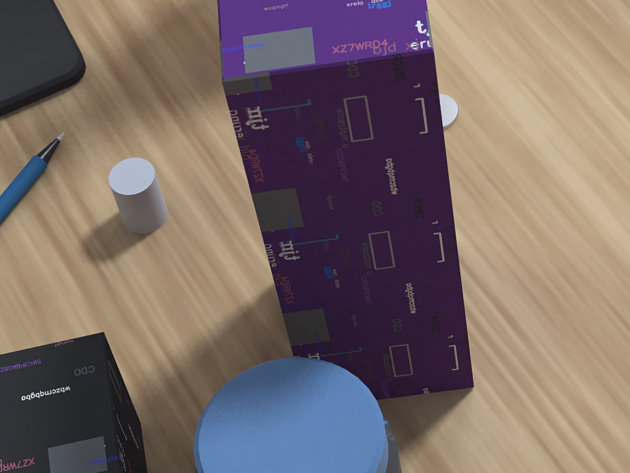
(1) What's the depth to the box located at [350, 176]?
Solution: It's about 23.9 in away.
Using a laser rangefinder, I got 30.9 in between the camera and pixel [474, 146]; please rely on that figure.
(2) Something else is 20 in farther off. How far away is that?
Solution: That would be 50.9 in.
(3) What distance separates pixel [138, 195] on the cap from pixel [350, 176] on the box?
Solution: I get 6.9 in.
